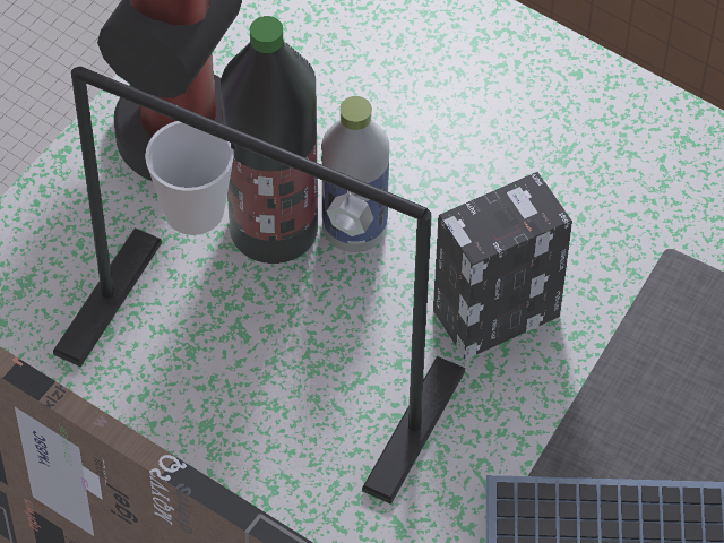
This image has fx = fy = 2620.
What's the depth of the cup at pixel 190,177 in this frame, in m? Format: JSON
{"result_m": 2.29}
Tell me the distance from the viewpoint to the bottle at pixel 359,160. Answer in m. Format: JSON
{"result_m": 2.46}
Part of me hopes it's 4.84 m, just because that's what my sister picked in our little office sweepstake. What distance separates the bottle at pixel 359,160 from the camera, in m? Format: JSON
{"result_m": 2.46}
